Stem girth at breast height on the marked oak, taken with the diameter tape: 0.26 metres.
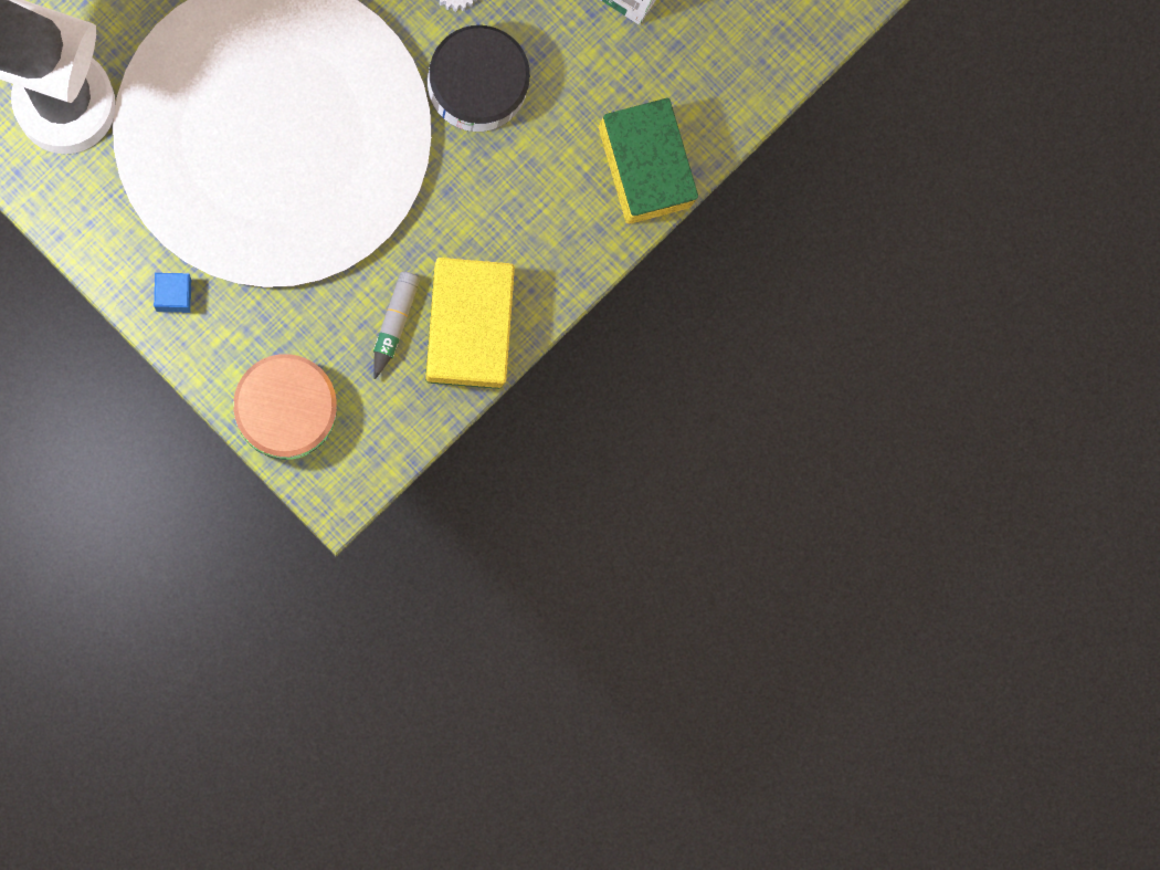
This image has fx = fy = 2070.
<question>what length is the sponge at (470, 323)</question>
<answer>Along its longest axis, the sponge at (470, 323) measures 0.1 metres.</answer>
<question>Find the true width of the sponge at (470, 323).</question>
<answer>The sponge at (470, 323) measures 0.07 metres across.</answer>
